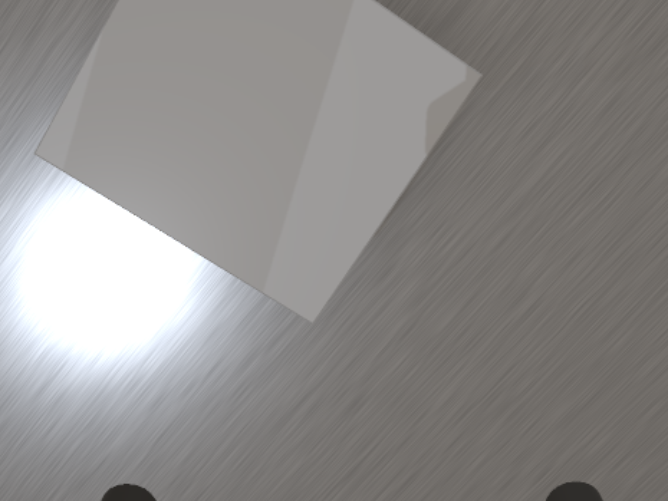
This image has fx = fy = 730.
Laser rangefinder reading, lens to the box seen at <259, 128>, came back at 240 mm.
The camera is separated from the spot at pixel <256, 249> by 250 mm.
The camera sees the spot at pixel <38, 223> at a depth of 316 mm.
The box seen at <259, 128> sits 240 mm from the camera.
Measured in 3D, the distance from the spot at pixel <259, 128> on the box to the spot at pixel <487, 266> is 129 mm.
